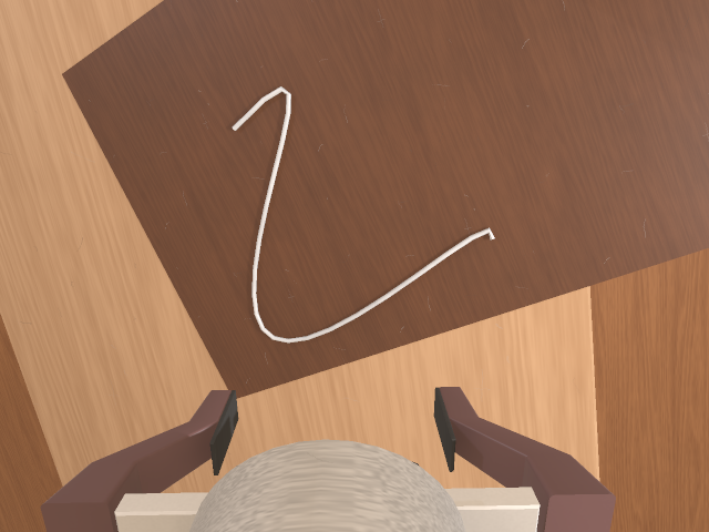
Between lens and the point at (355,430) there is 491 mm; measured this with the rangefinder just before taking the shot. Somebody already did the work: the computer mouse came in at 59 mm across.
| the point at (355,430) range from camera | 491 mm |
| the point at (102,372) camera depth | 558 mm |
